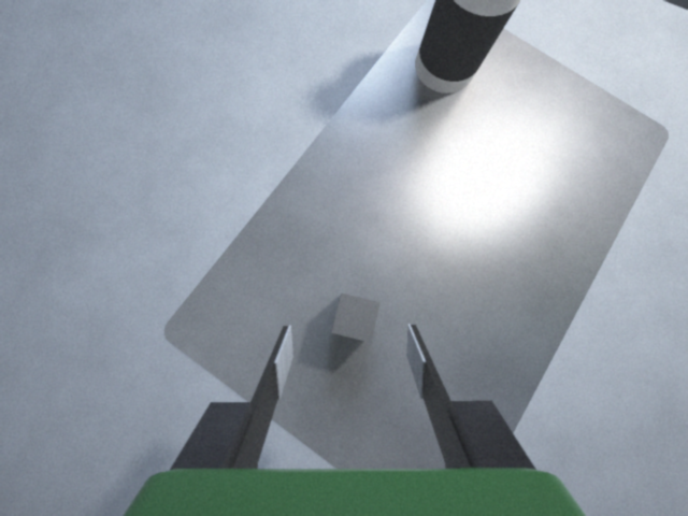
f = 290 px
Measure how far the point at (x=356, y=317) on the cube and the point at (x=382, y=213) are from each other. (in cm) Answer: 10.1 cm
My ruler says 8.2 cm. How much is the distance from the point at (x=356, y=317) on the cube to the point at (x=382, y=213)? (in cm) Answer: 8.2 cm
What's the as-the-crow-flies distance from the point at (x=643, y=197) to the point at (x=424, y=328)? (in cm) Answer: 20.5 cm
